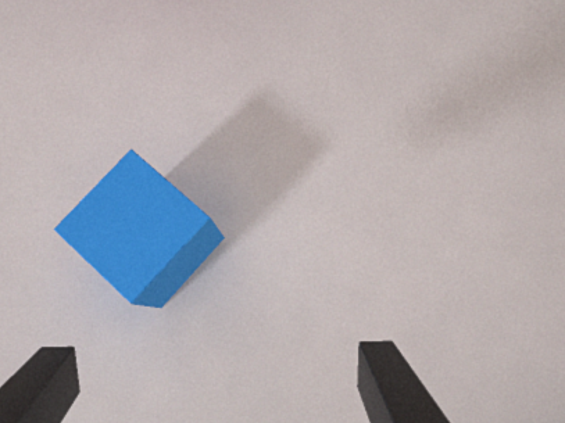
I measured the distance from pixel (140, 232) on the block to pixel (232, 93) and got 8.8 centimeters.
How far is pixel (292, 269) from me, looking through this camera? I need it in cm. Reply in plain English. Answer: Measured from the camera, pixel (292, 269) is 19.7 centimeters away.
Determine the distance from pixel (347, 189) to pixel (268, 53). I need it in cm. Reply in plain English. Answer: A straight line from pixel (347, 189) to pixel (268, 53) would be 7.6 centimeters long.
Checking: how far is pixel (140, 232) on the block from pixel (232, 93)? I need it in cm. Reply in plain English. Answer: The straight-line distance between pixel (140, 232) on the block and pixel (232, 93) is 8.8 centimeters.
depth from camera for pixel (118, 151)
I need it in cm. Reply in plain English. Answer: The depth of pixel (118, 151) is 21.1 centimeters.
